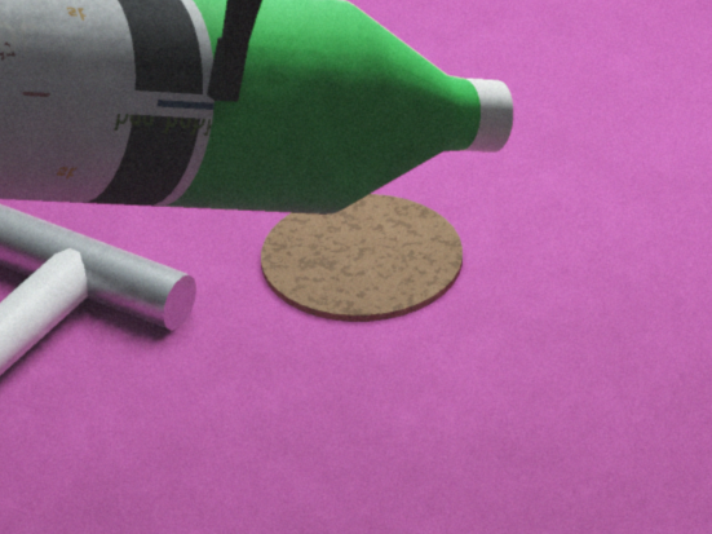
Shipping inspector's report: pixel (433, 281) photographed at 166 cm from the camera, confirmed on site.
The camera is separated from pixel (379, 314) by 165 cm.
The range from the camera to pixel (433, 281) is 166 cm.
